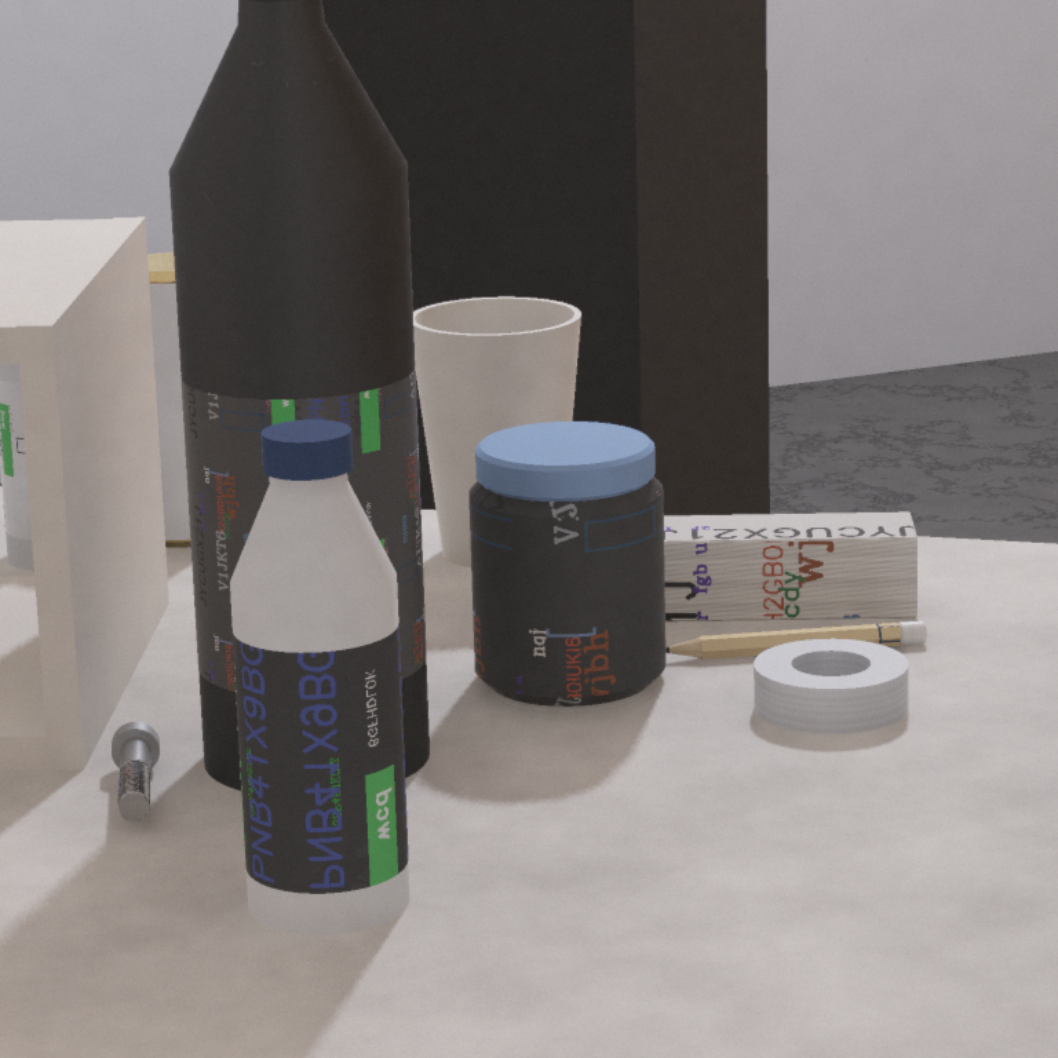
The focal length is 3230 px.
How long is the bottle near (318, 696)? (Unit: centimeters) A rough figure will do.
17 cm

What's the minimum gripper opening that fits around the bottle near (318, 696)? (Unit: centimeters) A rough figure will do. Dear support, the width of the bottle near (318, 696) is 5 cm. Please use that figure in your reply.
5 cm

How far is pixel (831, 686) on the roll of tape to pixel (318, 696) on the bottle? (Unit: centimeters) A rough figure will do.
25 cm

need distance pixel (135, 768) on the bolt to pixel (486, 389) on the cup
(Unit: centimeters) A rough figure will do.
29 cm

